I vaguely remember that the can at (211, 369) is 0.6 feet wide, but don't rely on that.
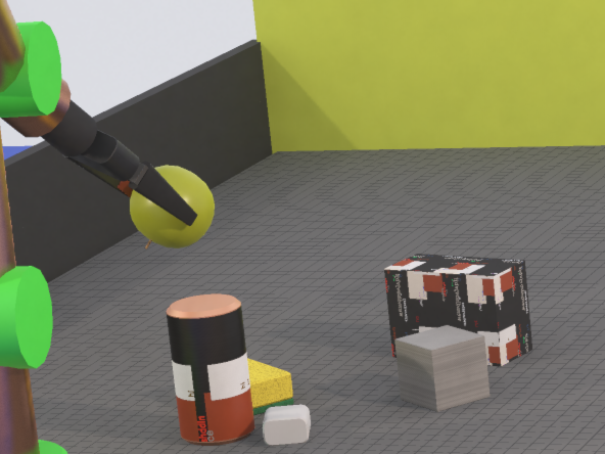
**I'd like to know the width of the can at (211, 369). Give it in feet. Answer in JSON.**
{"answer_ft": 0.2}

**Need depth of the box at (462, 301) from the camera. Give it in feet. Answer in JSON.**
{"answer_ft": 9.1}

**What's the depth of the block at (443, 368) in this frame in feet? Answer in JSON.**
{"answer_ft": 8.7}

